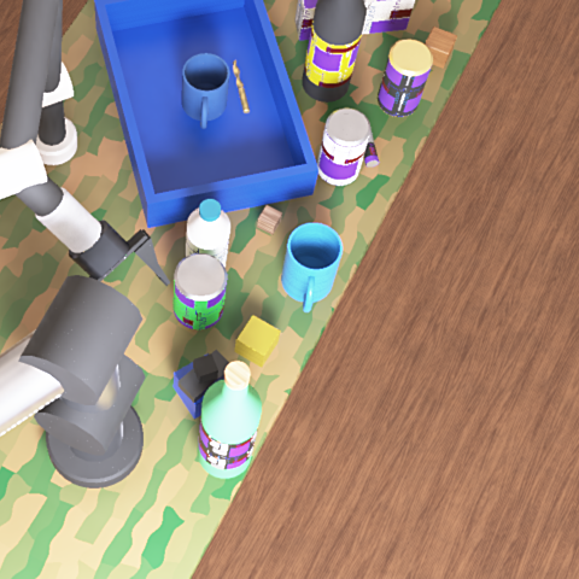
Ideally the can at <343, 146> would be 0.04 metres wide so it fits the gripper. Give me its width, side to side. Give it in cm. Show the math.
Distance ≈ 189.7 cm
Edges: (322, 141), (363, 151)
Span in the image = √((363 − 322)² + (151 − 141)²) = 42 px
Focal length ≈ 1290 px
True span = distance × span in the image / focal length = 189.7 × 42 / 1290 = 6.2 cm
